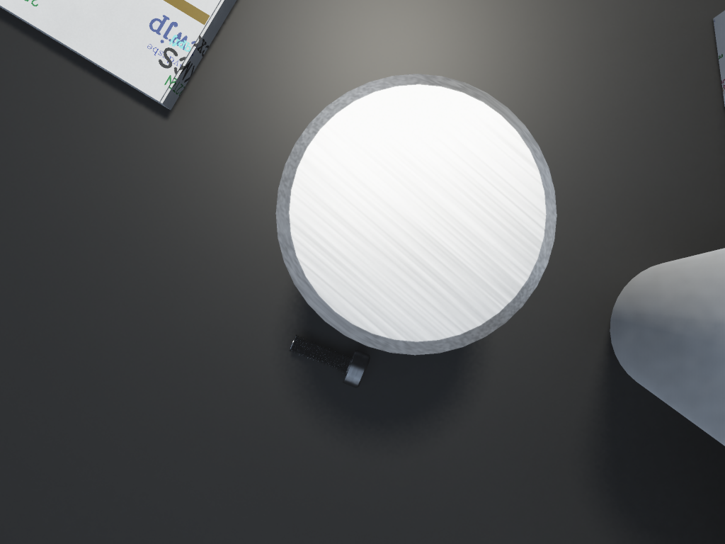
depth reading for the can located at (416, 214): 15.7cm
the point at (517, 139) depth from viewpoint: 15.7cm
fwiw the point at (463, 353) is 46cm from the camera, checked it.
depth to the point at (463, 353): 46cm
